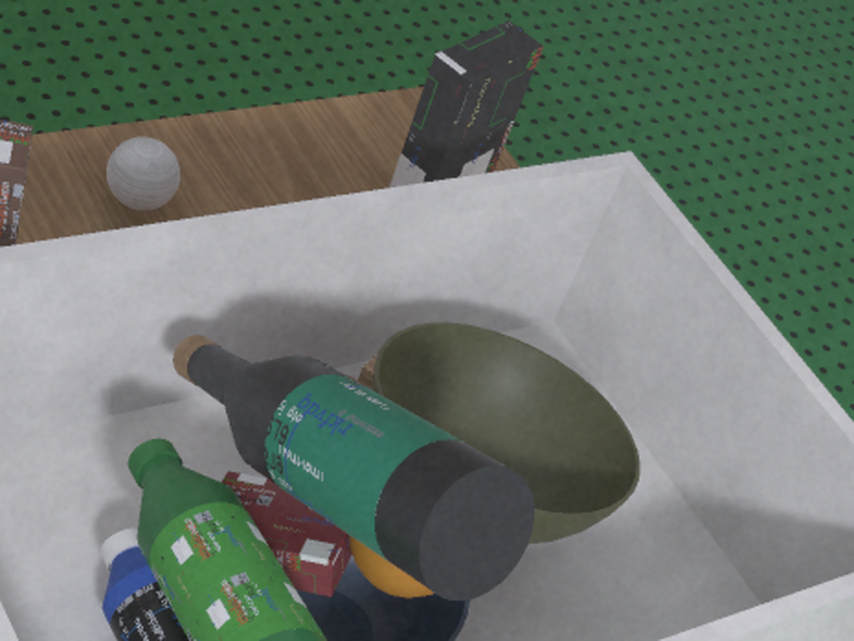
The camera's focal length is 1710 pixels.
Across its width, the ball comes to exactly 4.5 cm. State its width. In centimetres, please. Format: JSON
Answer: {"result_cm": 4.5}
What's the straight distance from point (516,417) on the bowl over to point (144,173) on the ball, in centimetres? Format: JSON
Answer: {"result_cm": 28.6}
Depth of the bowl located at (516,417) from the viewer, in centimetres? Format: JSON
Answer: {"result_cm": 102.2}
